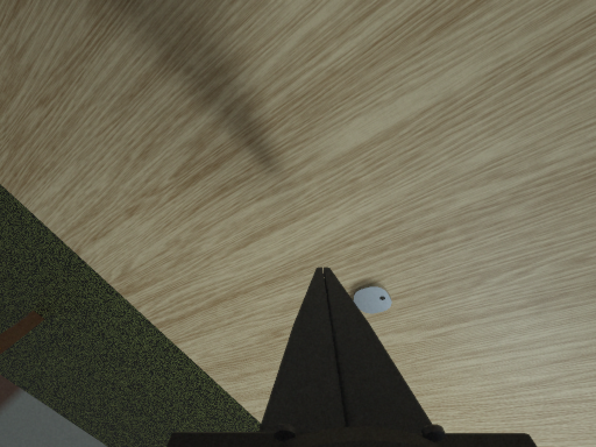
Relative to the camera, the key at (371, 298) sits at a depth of 20 centimeters.
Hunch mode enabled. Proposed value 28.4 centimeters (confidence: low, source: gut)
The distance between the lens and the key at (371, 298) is 20 centimeters.
